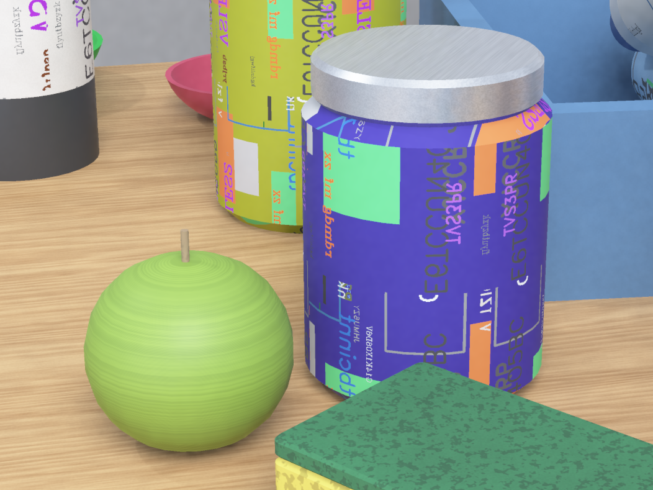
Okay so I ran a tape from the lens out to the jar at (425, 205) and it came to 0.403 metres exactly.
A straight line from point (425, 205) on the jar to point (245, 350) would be 0.058 metres long.
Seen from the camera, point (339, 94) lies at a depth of 0.406 metres.
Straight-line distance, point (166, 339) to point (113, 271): 0.146 metres.
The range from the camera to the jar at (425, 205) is 0.403 metres.
